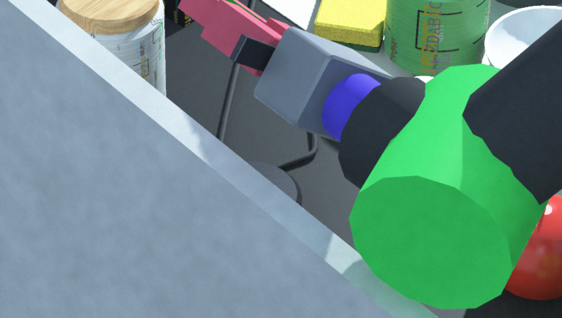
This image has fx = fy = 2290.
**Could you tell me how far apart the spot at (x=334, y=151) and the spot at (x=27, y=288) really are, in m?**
0.3 m.

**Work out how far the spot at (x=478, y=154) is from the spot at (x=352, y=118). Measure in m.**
0.1 m.

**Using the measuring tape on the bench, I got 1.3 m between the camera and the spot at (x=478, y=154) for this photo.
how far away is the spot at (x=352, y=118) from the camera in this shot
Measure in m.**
1.4 m.

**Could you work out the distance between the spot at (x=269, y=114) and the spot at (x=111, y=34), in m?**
0.2 m.

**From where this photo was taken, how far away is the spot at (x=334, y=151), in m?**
1.9 m.

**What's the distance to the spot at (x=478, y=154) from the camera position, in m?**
1.3 m.

